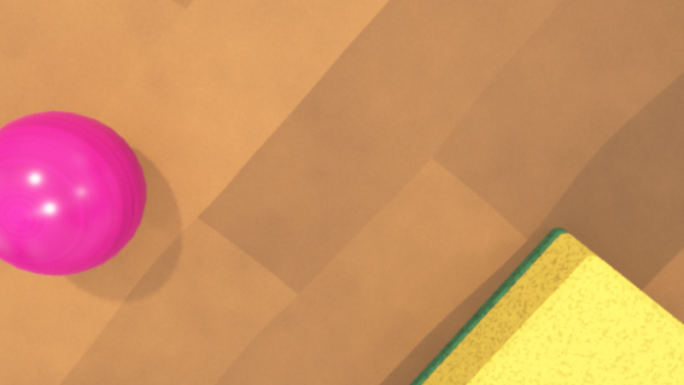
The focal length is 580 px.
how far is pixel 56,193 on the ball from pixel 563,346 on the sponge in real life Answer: roughly 6in
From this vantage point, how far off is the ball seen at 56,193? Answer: roughly 6in
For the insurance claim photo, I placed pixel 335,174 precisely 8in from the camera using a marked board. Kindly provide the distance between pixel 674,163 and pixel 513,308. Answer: roughly 3in
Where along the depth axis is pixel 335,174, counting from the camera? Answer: 8in
